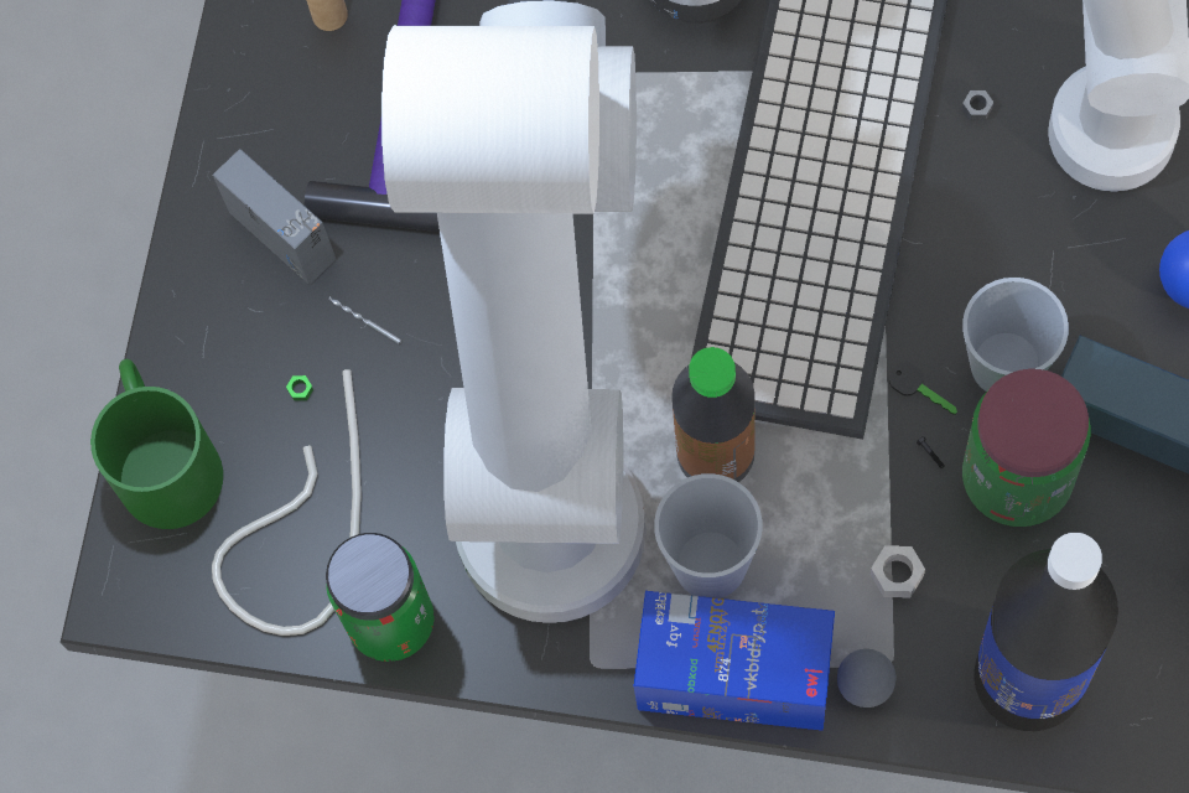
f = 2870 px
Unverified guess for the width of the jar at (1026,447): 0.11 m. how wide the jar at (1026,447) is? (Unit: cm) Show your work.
Depth ≈ 190.5 cm
Edge pixels: (970, 433), (1082, 461)
Size in pixels = √((1082 − 970)² + (461 − 433)²) = 115 px
Physical size = depth × size in pixels / focal length = 190.5 × 115 / 2870 = 7.6 cm
